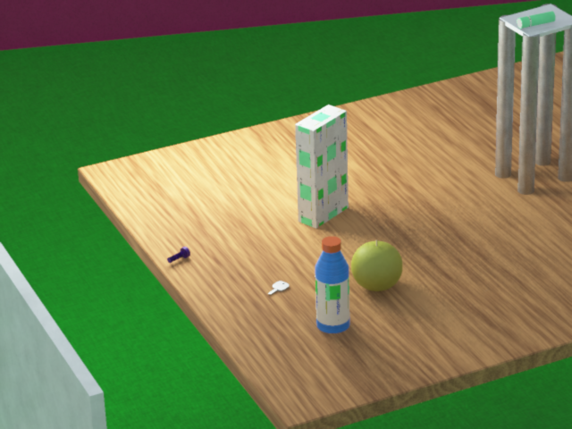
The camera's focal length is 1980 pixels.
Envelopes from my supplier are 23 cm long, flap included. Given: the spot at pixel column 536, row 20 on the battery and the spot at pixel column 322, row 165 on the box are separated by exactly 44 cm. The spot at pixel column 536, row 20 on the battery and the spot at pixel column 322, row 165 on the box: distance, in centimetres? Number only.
44

